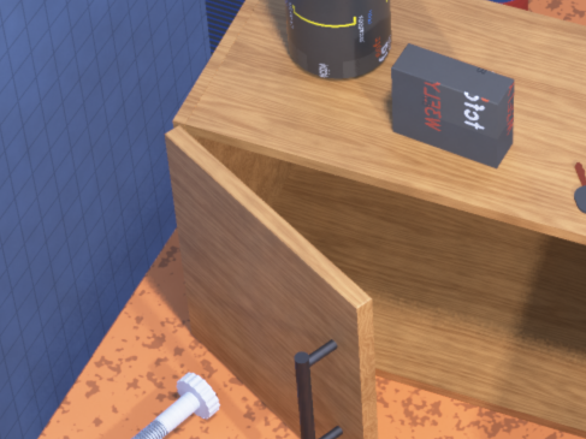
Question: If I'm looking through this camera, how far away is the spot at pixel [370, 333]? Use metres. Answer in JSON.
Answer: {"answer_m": 1.76}

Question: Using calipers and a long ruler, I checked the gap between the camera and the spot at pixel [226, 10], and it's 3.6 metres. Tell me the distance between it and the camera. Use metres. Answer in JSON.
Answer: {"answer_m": 3.6}

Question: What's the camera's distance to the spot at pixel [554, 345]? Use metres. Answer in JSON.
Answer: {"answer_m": 2}

